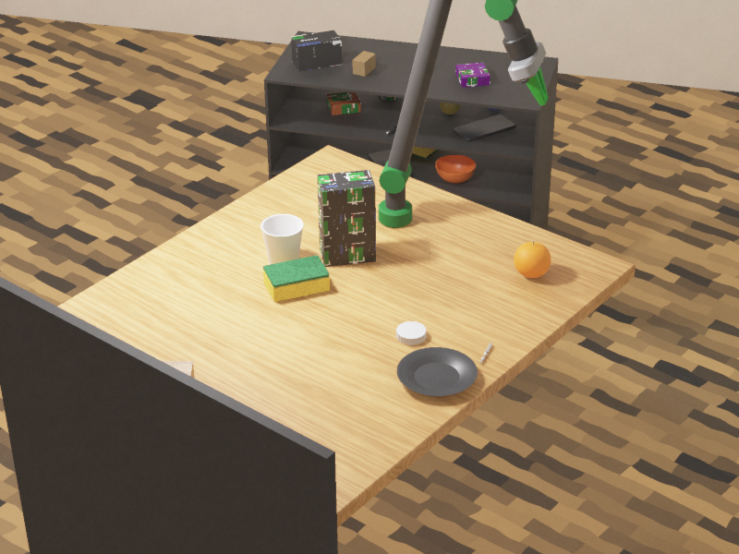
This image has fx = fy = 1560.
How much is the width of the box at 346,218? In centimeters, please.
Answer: 11 centimeters.
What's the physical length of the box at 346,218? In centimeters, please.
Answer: 18 centimeters.
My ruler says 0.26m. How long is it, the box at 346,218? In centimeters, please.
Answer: 26 centimeters.
